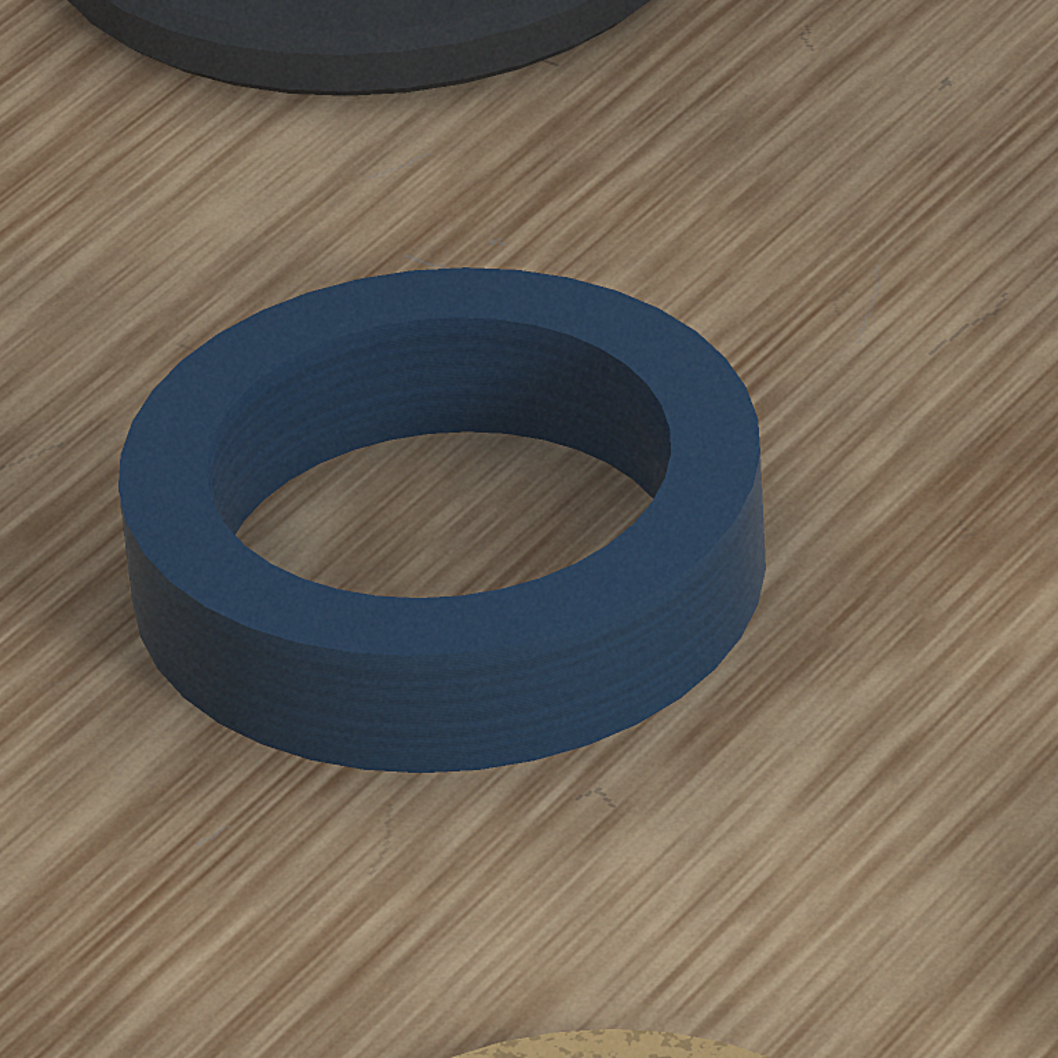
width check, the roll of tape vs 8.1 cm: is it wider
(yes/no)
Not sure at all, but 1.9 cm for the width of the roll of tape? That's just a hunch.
Yes
